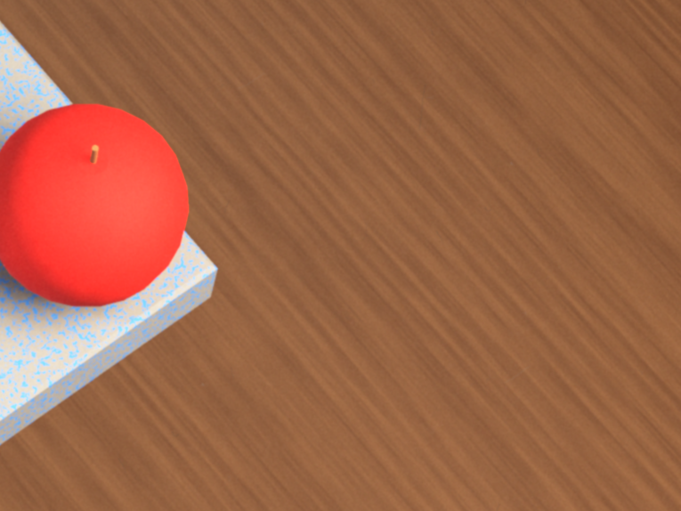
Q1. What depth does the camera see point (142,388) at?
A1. about 2.29 m

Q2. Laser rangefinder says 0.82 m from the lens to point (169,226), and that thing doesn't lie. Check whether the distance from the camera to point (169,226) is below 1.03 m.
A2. yes

